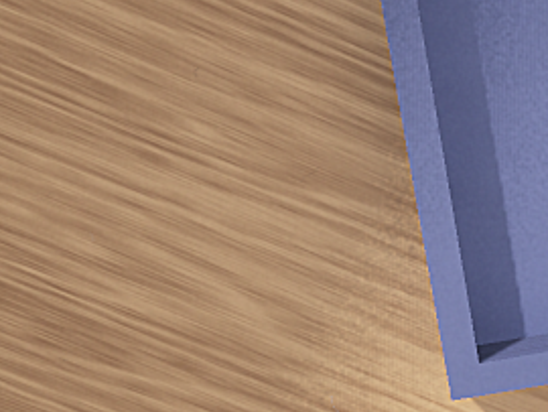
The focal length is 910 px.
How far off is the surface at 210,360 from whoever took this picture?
225 millimetres

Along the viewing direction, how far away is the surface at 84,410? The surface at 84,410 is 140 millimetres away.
140 millimetres

